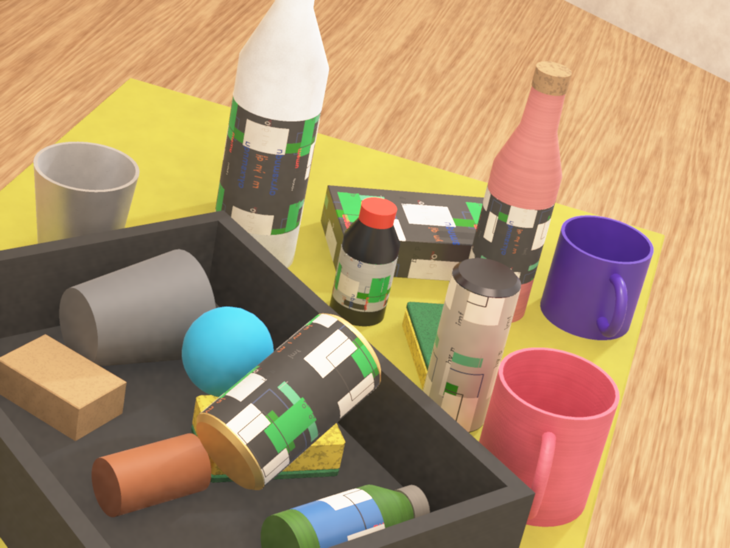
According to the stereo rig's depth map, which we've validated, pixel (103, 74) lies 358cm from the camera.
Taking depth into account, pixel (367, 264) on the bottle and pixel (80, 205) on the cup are 24cm apart.
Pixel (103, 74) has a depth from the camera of 358cm.
